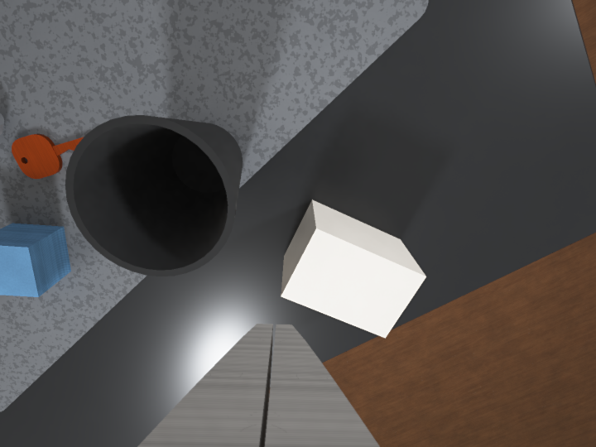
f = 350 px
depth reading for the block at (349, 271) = 7.6 inches
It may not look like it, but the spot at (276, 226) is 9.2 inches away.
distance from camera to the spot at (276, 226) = 9.2 inches
